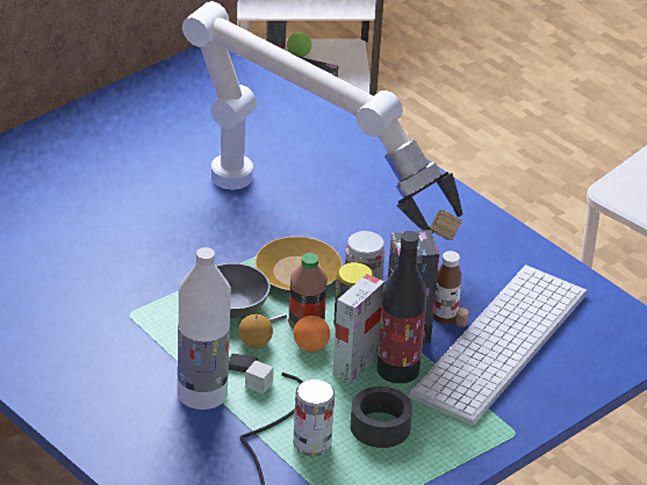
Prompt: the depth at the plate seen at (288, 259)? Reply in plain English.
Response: Somewhere near 15.1 ft.

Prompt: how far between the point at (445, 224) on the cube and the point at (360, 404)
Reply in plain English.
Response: roughly 1.5 ft

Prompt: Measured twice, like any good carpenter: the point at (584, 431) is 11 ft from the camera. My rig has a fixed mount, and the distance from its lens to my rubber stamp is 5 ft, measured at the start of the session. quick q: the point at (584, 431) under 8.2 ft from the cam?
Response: No.

